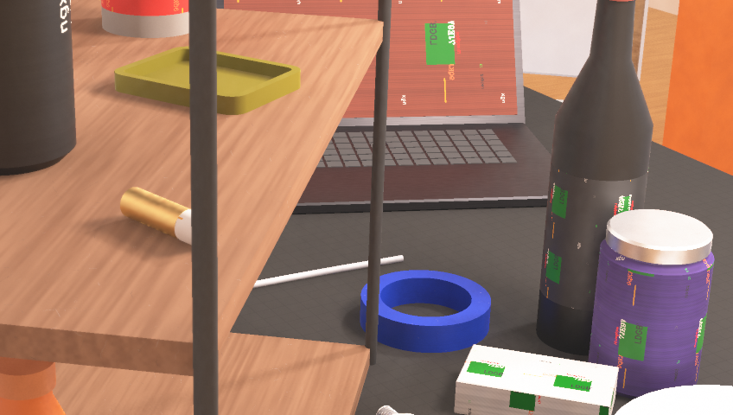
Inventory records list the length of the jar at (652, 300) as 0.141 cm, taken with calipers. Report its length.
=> About 0.141 m, going by the photo. Is 0.141 cm a typo?
